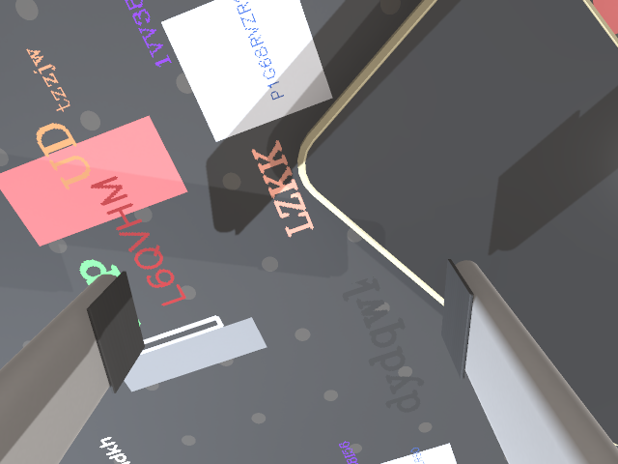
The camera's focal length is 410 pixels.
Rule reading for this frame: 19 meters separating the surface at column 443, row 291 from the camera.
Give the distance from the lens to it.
19 meters can't be right. It looks like about 0.115 meters.
